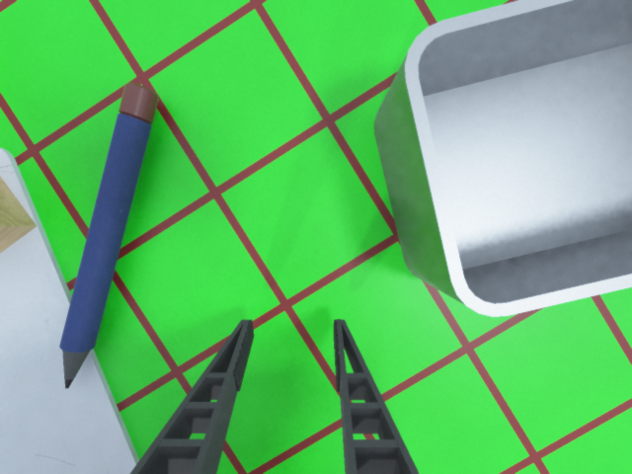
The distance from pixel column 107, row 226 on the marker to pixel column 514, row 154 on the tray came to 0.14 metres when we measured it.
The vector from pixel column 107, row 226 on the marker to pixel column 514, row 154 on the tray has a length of 0.14 metres.
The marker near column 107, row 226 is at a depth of 0.101 metres.
